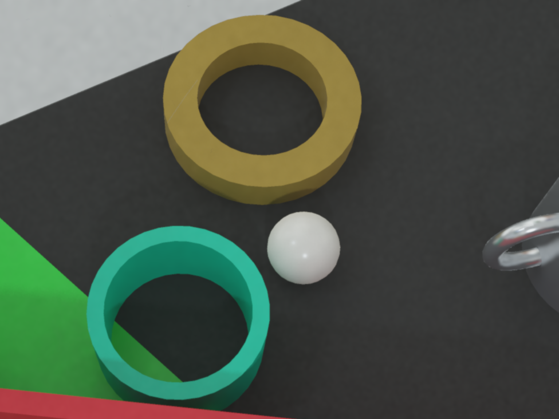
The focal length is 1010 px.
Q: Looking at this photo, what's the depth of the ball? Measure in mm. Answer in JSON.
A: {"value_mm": 535}
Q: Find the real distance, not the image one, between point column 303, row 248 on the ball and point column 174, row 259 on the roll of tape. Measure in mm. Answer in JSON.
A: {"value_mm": 71}
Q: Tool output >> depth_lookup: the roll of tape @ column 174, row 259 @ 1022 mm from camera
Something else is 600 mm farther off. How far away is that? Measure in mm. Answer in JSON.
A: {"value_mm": 1622}
